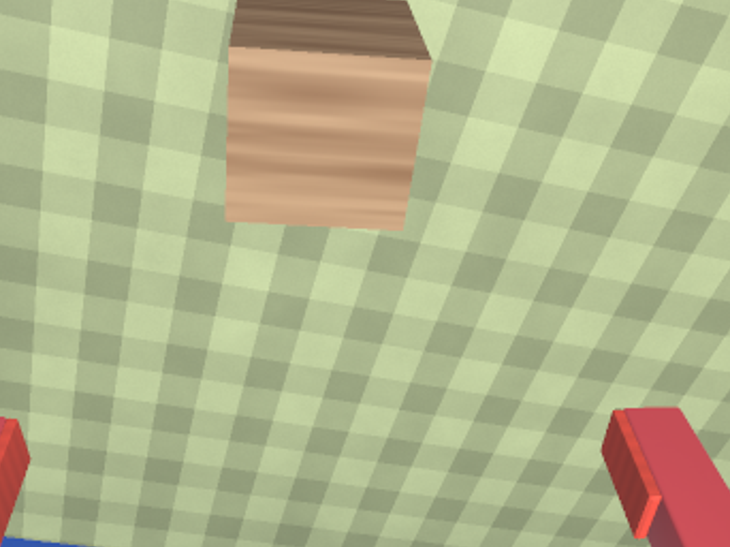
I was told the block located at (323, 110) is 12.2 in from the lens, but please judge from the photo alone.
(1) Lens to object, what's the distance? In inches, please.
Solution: That's 7.6 in.
